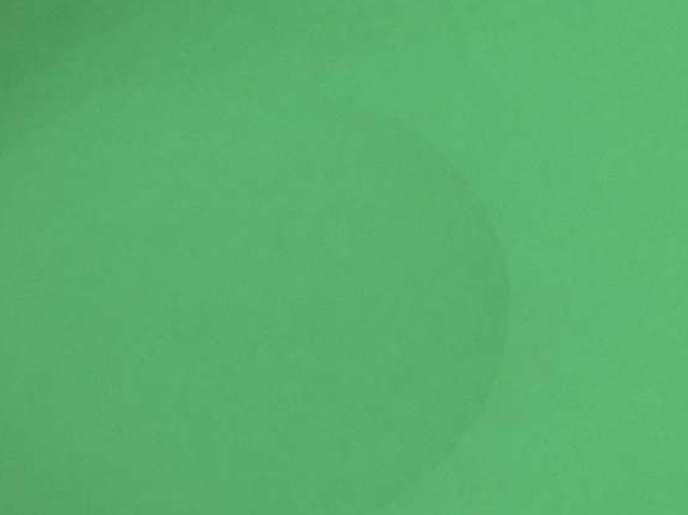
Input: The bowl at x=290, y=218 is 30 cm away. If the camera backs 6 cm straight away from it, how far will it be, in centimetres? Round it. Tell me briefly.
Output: That would be 36 cm.
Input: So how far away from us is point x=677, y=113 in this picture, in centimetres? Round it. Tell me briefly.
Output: It's 30 cm away.
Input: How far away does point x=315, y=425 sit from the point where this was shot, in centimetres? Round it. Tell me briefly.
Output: Depth: 29 cm.
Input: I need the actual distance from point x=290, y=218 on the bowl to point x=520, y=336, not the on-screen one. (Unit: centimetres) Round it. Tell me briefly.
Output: 3 cm
